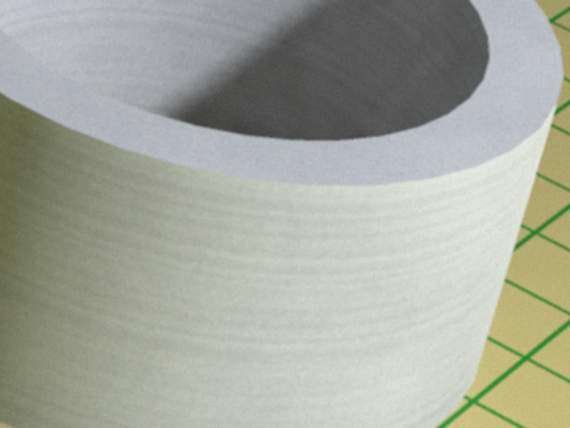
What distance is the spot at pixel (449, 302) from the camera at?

46.1 cm

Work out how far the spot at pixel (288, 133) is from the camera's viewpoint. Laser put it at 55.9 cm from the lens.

55.9 cm

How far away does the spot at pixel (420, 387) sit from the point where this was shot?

49.9 cm

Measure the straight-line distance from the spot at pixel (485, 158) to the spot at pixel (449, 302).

2.5 cm

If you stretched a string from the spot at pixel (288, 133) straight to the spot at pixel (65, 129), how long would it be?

10.2 cm

